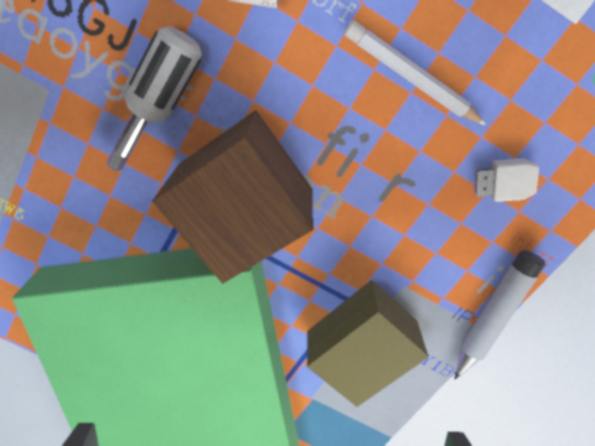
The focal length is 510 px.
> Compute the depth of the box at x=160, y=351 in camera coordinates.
approx. 292 millimetres
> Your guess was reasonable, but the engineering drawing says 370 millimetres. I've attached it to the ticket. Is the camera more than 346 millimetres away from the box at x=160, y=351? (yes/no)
yes
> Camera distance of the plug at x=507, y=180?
approx. 344 millimetres
